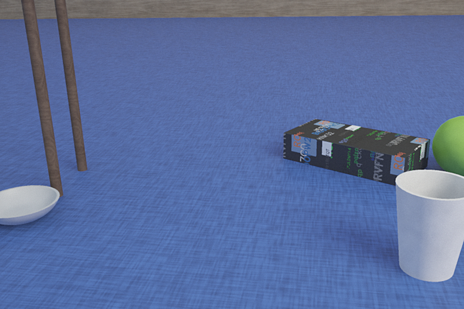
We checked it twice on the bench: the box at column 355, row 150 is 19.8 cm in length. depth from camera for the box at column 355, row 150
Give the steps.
True span ≈ 19.8 cm (as stated)
Edges: (283, 139), (427, 165)
Span in the image = sqrt((427 - 283)^2 + (165 - 139)^2) = 146 px
Focal length ≈ 510 px
Distance = focal length * true span / span in the image = 510 * 19.8 / 146 = 69.2 cm
